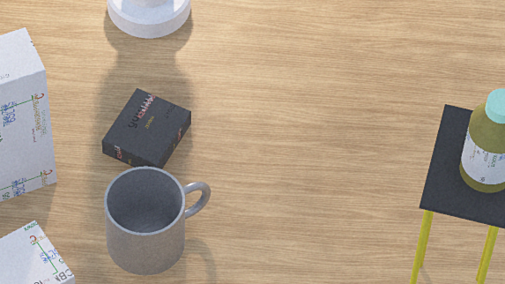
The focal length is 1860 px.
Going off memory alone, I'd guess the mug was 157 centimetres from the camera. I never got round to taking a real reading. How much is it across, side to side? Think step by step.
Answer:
Depth ~ 201.3 cm
Opposite edges: (104, 208), (184, 232)
Size in pixels = sqrt((184 - 104)**2 + (232 - 208)**2) = 84 px
Real size = depth * size in pixels / focal length = 201.3 * 84 / 1860 = 9.1 cm
